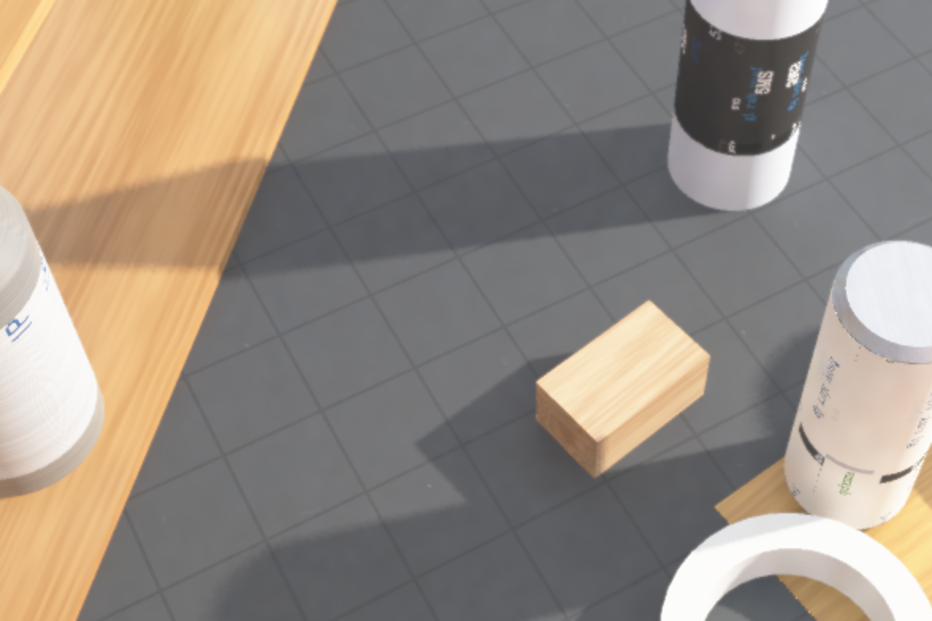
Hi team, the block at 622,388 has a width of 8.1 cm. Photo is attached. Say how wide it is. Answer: 8.1 cm
